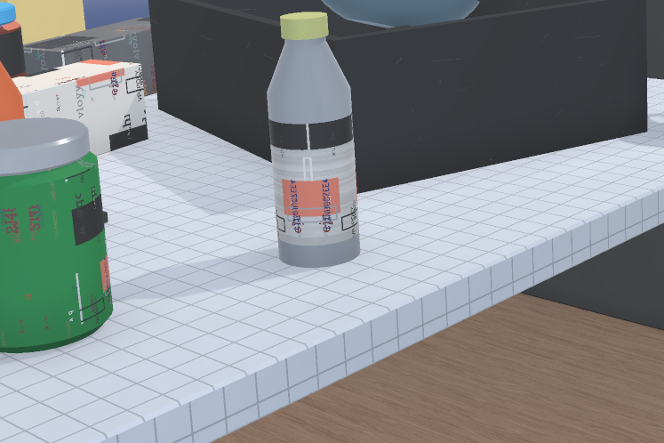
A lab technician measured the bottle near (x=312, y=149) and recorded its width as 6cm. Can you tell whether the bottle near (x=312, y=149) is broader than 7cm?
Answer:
No.
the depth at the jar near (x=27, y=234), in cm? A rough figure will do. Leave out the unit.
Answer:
80
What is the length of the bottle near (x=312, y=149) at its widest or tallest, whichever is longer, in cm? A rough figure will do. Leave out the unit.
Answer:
19
